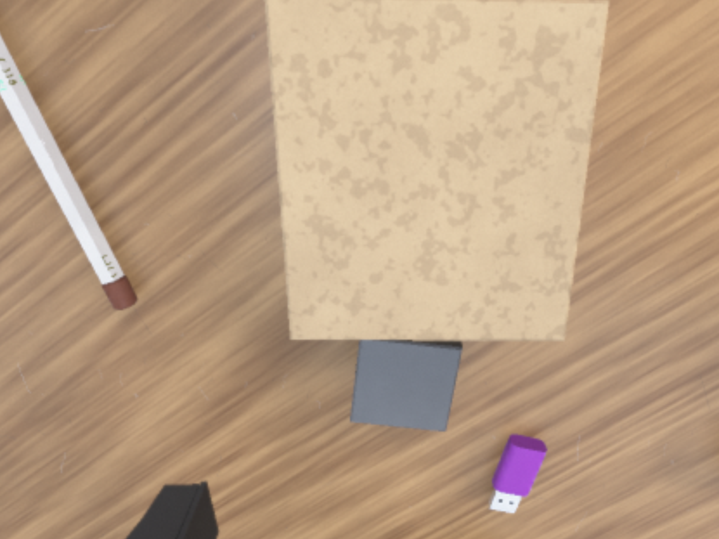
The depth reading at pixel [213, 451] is 11 inches.
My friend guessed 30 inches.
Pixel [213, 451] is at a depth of 11 inches.
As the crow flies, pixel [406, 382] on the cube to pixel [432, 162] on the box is 3.8 inches.
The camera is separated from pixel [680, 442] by 10.4 inches.
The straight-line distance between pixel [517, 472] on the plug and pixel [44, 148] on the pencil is 8.6 inches.
